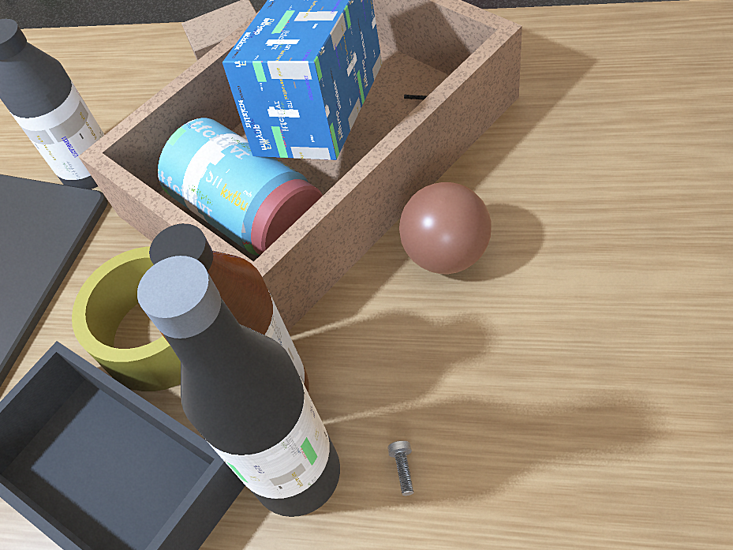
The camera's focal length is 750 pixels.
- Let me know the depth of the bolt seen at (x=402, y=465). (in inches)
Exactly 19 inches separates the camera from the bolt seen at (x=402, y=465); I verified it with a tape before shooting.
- That's given as 19 inches.
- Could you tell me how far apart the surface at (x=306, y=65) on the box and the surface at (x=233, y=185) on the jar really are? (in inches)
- I get 4.3 inches.
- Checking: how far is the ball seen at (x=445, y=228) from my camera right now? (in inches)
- It's 20.5 inches away.
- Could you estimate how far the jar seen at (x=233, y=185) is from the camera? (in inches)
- It's 21.8 inches away.
